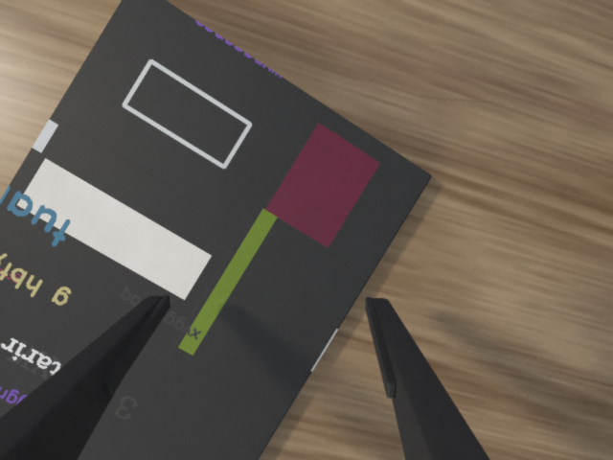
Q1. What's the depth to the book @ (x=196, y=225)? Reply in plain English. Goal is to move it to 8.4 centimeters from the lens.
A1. The camera is 16.2 centimeters from the book @ (x=196, y=225).

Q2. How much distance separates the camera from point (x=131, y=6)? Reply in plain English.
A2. Close to 15.5 centimeters.

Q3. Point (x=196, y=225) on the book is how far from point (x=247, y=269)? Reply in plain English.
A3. That's roughly 2.5 centimeters.

